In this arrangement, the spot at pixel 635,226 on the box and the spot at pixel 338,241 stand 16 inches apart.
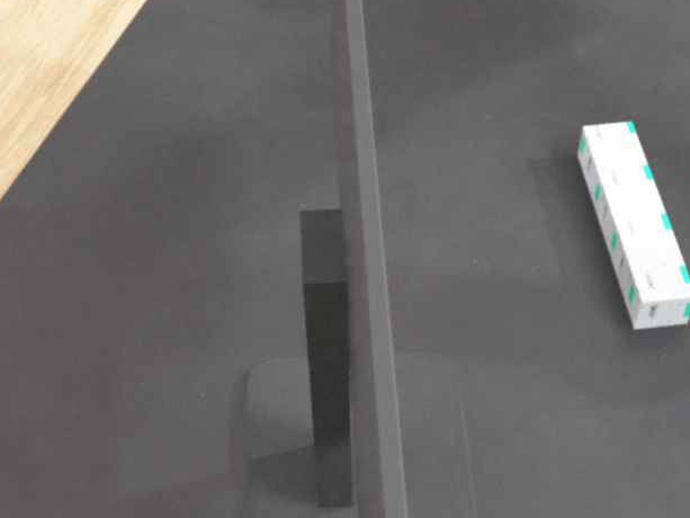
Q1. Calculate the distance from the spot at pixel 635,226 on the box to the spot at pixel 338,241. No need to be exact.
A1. 16 inches

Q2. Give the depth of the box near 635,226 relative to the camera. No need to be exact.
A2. 41 inches

